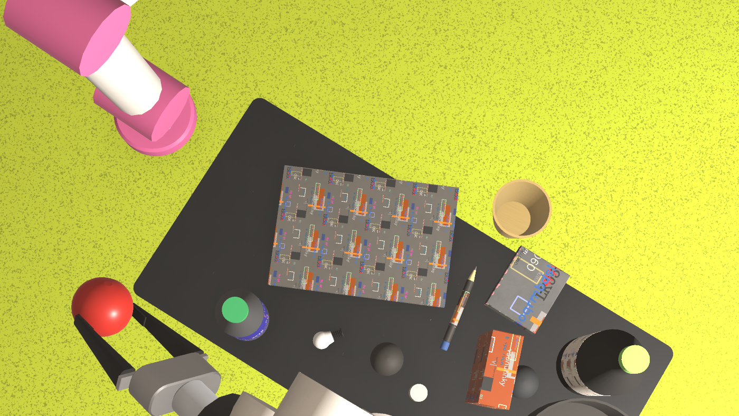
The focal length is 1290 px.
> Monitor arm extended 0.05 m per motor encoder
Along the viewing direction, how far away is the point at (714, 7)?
~1.74 m
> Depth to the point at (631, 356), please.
~1.37 m
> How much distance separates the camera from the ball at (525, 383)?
~1.62 m
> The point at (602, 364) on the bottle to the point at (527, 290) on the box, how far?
~0.23 m
